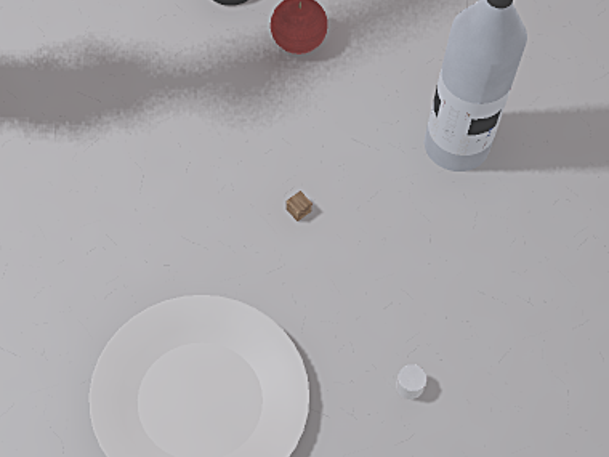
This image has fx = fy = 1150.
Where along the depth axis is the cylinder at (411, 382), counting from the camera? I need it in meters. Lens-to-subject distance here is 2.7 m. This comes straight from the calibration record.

2.7 m.

